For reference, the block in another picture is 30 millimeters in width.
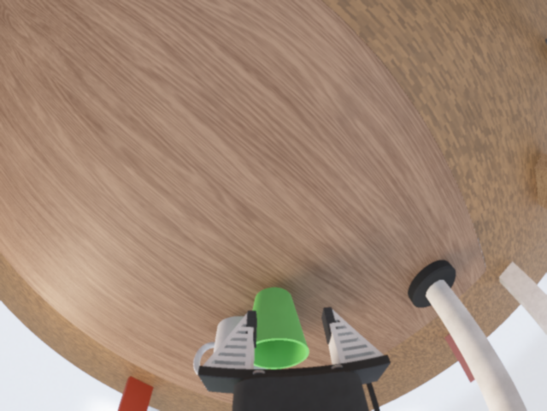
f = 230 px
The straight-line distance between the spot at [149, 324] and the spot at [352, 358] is 371 millimeters.
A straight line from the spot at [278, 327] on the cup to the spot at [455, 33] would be 1574 millimeters long.
